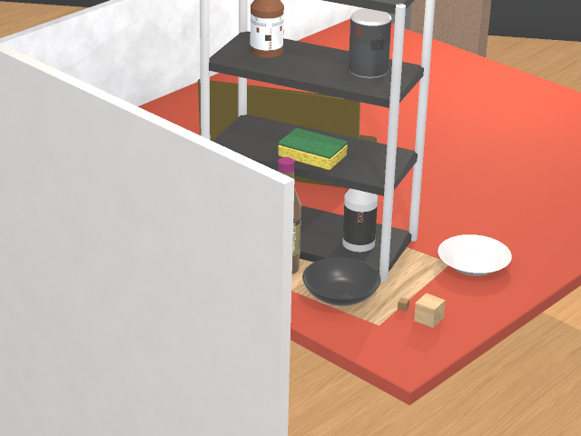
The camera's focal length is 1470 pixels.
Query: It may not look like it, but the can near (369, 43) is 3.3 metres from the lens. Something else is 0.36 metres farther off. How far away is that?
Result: That would be 3.66 metres.
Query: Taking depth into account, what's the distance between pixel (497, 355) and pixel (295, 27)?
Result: 1.22 metres
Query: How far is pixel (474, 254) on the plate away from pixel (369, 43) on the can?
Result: I get 0.62 metres.
